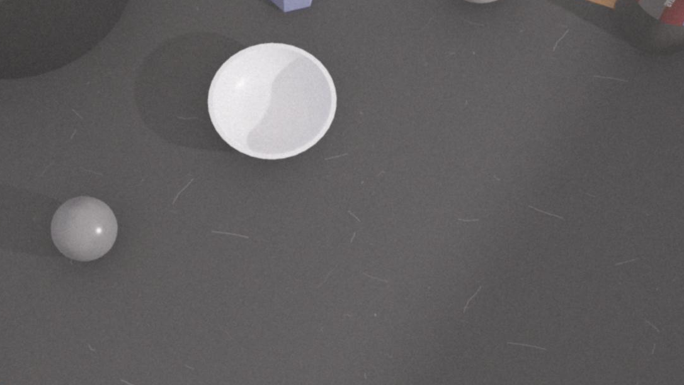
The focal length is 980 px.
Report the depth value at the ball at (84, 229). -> approx. 579 millimeters
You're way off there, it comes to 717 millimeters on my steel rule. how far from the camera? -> 717 millimeters
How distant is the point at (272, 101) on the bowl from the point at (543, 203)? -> approx. 234 millimeters
